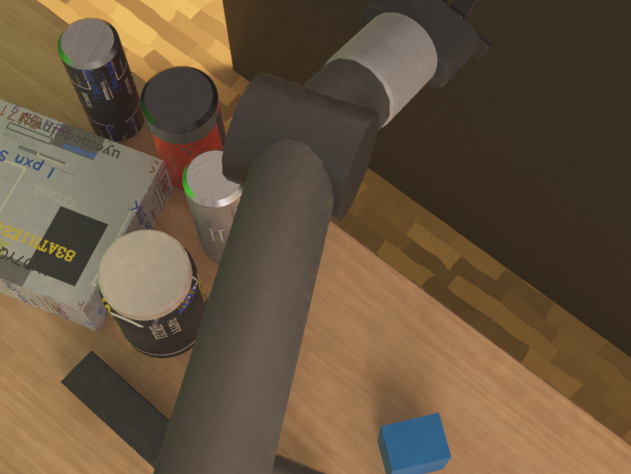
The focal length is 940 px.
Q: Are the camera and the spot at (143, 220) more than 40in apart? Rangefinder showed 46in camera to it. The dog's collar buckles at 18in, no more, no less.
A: Yep
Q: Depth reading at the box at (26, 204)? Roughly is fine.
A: Approx. 45in
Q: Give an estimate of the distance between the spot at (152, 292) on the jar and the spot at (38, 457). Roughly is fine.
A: Approx. 10in
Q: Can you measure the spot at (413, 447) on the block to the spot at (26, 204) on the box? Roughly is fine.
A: Approx. 21in
